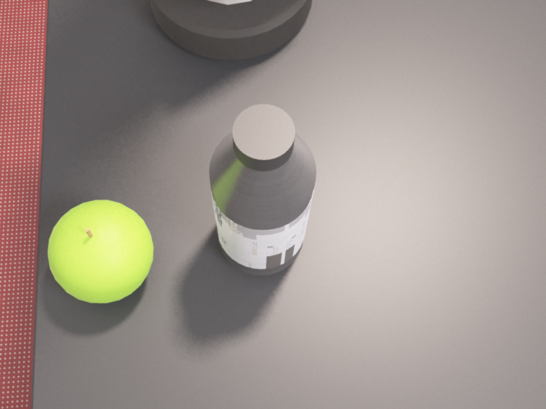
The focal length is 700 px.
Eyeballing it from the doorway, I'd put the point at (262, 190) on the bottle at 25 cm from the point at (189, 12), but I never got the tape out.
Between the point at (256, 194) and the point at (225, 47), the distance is 18.4 cm.
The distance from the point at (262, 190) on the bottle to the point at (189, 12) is 19.9 cm.
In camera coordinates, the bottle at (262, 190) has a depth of 35.1 cm.
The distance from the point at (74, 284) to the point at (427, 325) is 22.1 cm.
